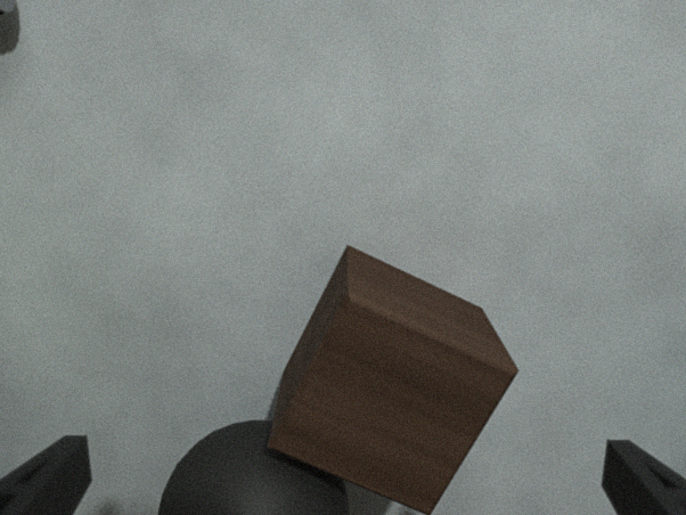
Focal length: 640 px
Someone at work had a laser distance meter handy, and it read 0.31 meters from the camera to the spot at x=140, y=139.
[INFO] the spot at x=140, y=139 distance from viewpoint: 0.31 meters
